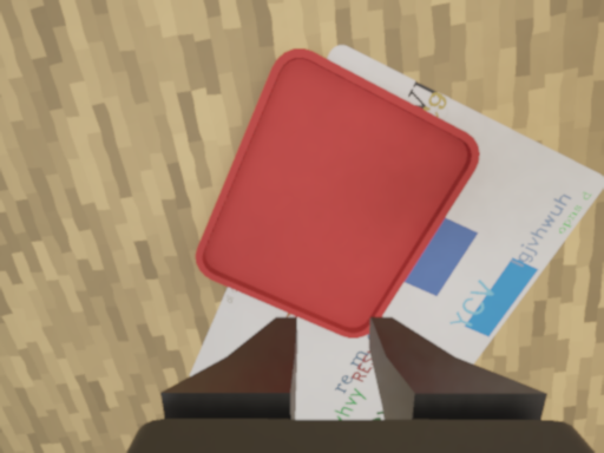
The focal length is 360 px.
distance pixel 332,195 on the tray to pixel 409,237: 9 centimeters
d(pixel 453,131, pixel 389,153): 6 centimeters
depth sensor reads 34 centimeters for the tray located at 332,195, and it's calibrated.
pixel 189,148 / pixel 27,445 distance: 44 centimeters
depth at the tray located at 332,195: 34 centimeters
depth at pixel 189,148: 33 centimeters
